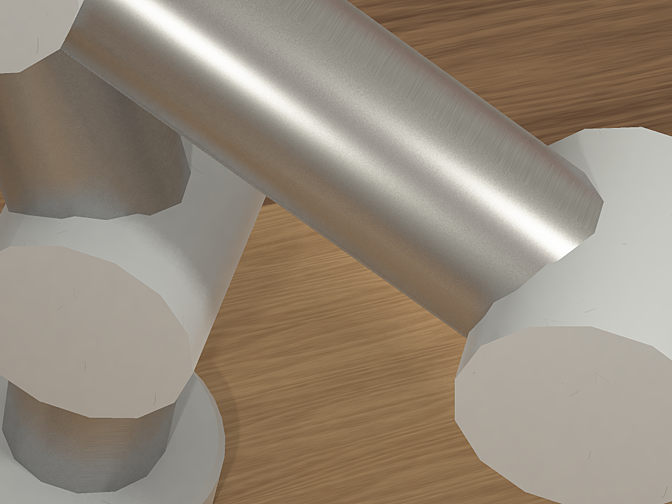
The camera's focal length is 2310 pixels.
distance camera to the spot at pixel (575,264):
90 centimetres.
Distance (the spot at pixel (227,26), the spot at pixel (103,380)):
21 centimetres.
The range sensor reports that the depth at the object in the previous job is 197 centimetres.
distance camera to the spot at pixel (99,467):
110 centimetres.
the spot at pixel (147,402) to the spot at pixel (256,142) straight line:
17 centimetres.
